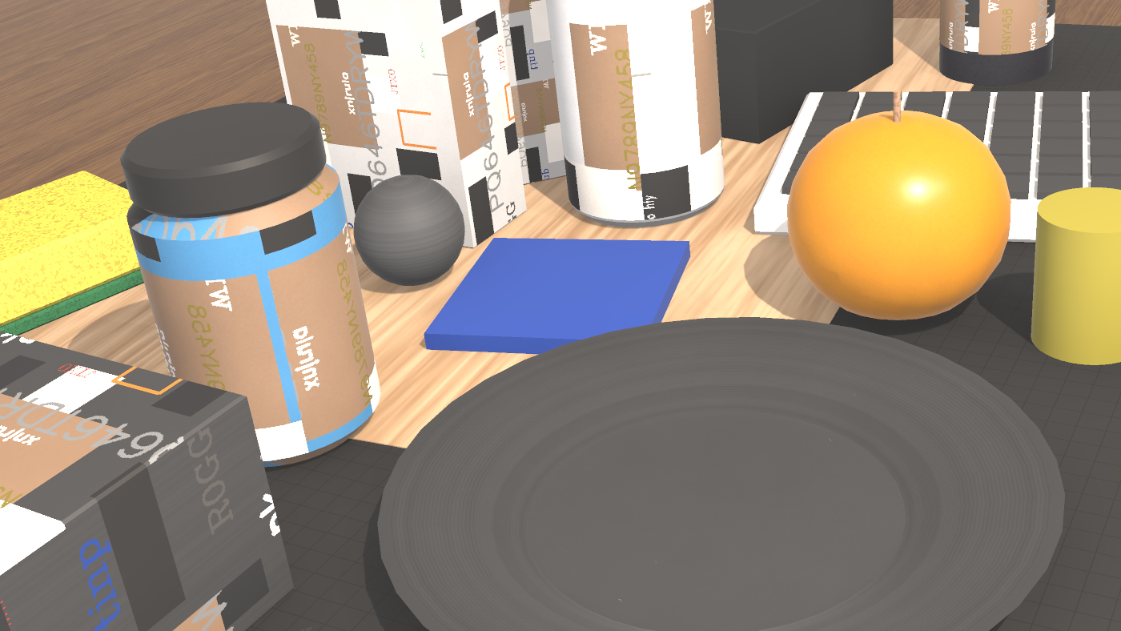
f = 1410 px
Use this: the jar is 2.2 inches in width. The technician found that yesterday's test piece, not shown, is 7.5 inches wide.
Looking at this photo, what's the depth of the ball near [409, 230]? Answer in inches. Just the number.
18.5
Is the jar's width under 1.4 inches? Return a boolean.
False
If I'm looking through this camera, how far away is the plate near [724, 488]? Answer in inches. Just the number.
14.1
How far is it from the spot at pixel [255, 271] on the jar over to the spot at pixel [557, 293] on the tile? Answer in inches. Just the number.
4.9
